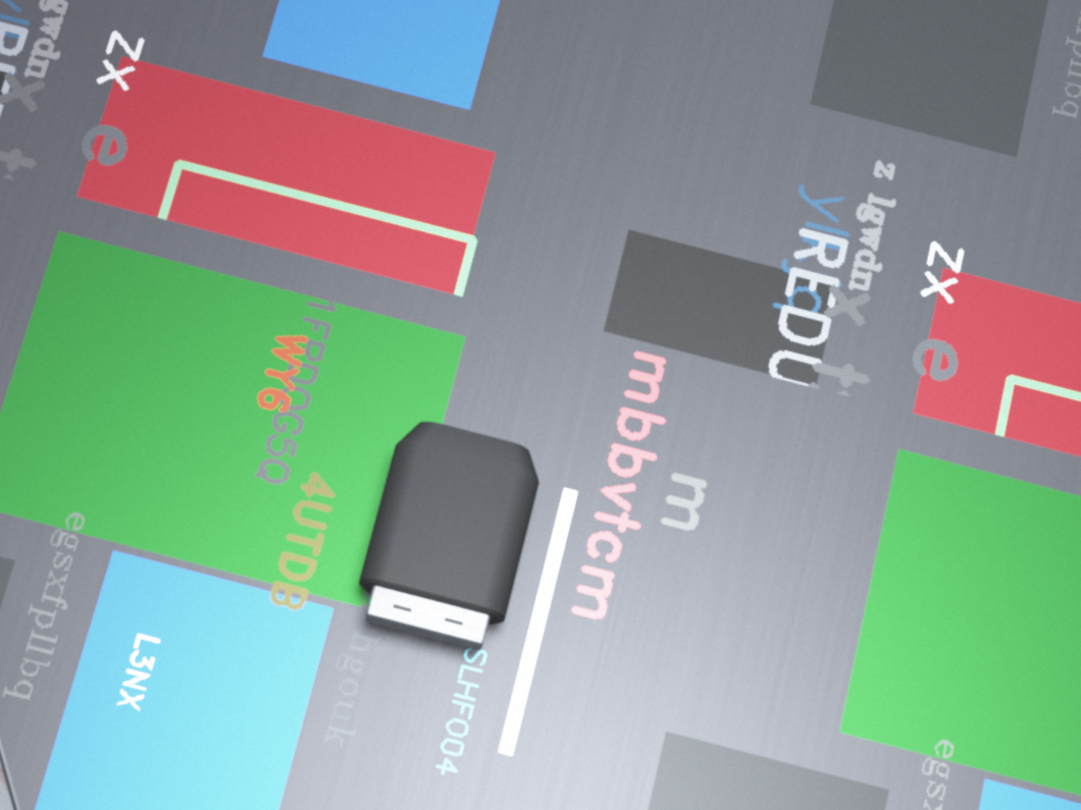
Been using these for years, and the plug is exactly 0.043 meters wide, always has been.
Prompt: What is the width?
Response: 0.043 meters

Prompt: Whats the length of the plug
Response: 0.062 meters

